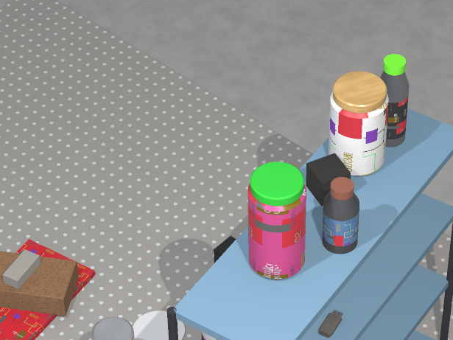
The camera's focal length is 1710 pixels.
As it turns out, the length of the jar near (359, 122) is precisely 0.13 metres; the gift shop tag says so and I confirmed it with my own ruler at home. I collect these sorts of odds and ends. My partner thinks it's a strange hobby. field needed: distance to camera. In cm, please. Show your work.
Actual span ≈ 13.0 cm (given)
Edge pixels: (356, 175), (360, 72)
Span in pixels = √((360 - 356)² + (175 - 72)²) = 103 px
Depth = focal length · actual span / span in pixels = 1710 · 13.0 / 103 = 215.8 cm
